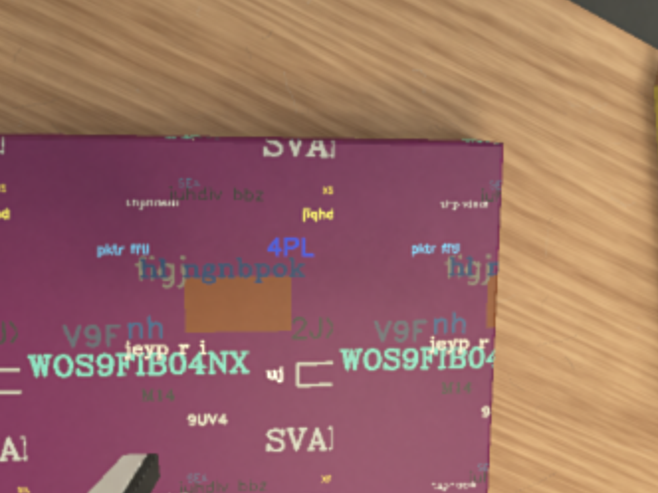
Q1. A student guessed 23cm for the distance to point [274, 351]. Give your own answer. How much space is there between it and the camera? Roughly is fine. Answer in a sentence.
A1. The range from the camera to point [274, 351] is 19cm.

